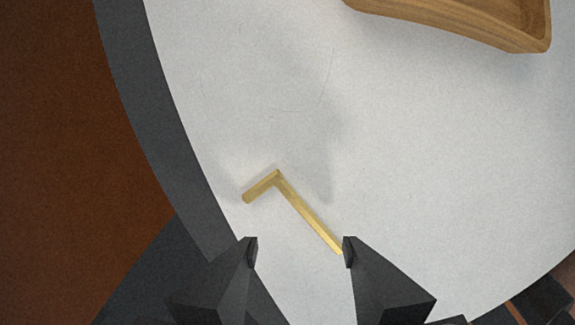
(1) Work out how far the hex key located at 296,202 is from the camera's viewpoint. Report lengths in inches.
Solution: 4.6 inches
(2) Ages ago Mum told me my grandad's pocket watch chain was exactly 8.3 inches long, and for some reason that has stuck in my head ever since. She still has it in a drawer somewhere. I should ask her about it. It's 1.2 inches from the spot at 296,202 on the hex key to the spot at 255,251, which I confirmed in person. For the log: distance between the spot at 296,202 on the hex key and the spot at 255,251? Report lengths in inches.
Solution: 1.2 inches
